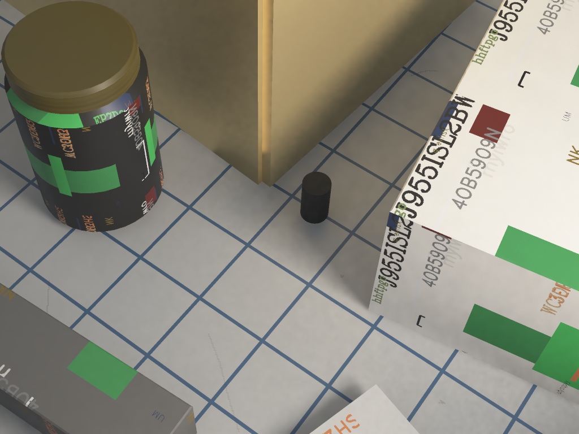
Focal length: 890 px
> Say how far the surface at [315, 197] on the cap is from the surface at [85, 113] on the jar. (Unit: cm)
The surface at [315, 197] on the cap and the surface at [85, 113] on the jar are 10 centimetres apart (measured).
10 centimetres
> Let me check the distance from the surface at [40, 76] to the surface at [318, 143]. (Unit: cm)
13.8 centimetres
